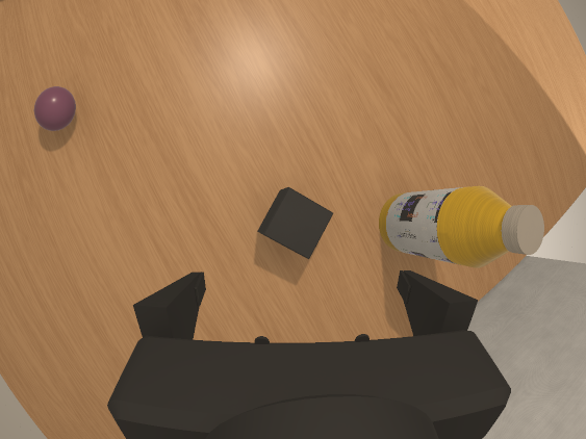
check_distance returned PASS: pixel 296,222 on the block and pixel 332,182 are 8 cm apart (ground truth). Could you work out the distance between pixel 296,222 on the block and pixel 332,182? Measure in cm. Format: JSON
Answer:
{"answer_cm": 8}
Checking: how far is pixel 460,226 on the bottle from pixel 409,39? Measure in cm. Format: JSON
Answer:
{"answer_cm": 27.5}
